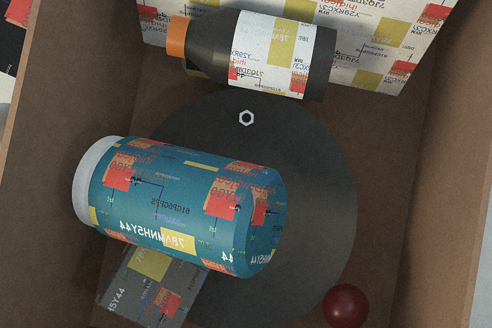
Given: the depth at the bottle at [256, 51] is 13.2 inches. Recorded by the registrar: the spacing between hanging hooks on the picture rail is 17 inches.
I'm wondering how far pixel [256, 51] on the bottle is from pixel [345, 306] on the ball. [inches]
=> 7.3 inches.
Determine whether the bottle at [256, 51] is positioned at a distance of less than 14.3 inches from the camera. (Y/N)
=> Y.
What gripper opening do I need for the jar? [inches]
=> 2.6 inches.
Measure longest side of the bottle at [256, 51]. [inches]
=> 4.1 inches.
